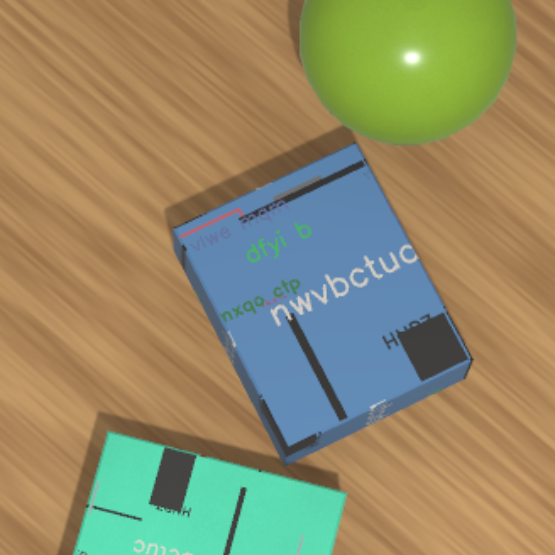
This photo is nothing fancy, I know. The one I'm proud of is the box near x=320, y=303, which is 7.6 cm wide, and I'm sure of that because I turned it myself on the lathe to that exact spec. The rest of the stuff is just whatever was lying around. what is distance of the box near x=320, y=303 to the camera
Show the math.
Physical span ≈ 7.6 cm (from the question)
Edges: (225, 351), (415, 254)
Apparent span = √((415 − 225)² + (351 − 254)²) = 213 px
Focal length ≈ 2460 px
Distance = focal length × physical span / apparent span = 2460 × 7.6 / 213 = 87.8 cm
